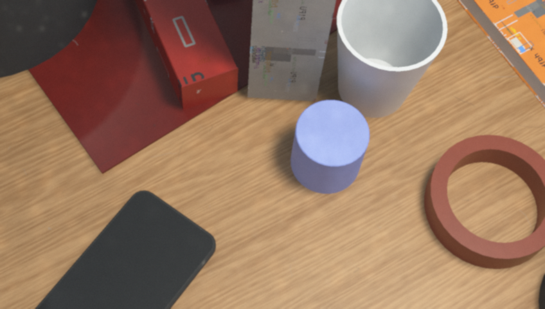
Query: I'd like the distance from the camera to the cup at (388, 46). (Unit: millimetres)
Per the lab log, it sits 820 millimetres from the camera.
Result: 820 millimetres.
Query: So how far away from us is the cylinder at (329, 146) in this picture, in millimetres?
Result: 735 millimetres.
